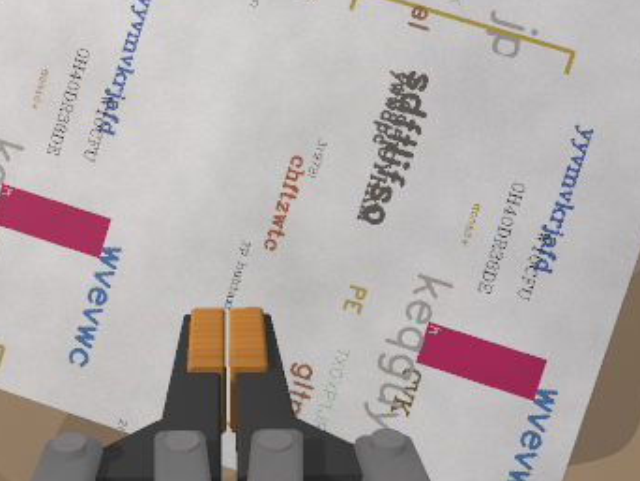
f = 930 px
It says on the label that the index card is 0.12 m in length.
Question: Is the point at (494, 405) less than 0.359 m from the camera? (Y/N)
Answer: Y

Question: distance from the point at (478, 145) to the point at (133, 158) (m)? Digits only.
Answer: 0.108

